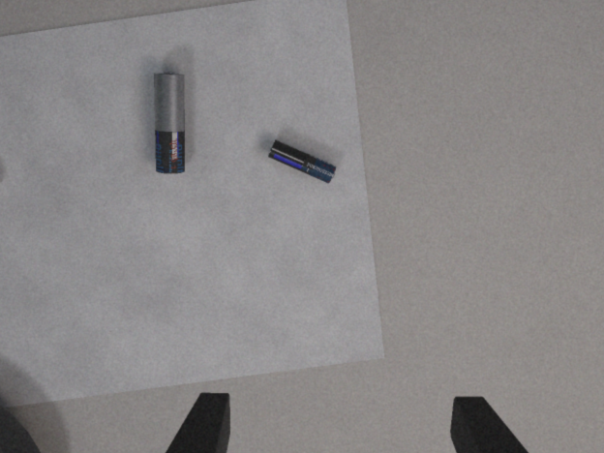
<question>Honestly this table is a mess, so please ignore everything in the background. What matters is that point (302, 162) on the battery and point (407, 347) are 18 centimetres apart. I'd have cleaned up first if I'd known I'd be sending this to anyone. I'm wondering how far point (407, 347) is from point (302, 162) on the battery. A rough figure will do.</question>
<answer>18 centimetres.</answer>
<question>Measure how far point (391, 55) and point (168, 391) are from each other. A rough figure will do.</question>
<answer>32 centimetres.</answer>
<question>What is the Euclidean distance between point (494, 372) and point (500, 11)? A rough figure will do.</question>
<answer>29 centimetres.</answer>
